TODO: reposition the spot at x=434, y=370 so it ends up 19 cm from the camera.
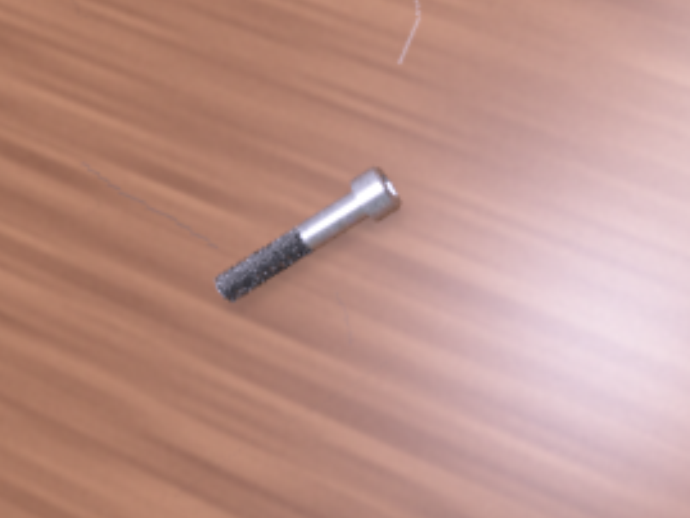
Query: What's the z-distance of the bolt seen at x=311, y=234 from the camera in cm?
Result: 18.1 cm
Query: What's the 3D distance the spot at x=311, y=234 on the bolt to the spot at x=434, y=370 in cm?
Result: 3.3 cm
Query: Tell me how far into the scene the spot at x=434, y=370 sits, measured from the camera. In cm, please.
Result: 17.8 cm
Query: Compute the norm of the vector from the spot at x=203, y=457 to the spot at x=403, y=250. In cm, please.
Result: 5.3 cm
